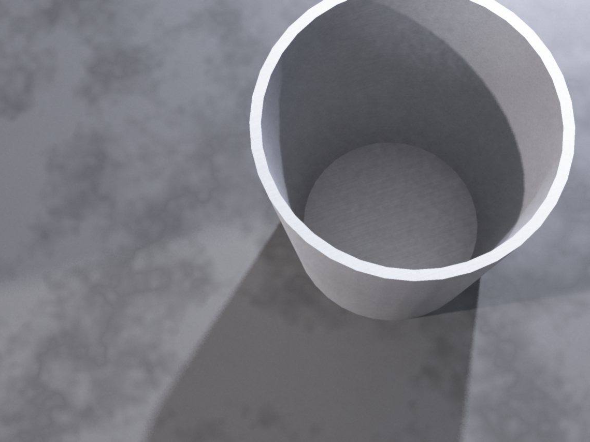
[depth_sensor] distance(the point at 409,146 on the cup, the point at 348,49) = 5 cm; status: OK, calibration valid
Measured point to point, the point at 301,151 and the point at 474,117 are 4 cm apart.
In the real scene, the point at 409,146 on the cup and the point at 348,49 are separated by 5 cm, point to point.
